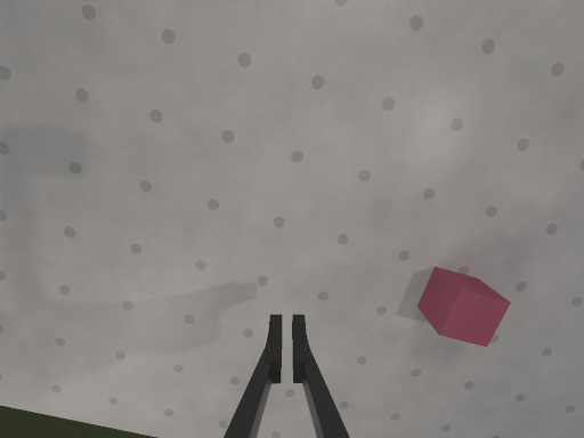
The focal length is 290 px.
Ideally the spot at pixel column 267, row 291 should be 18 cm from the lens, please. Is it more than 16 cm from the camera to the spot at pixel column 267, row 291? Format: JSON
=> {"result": true}
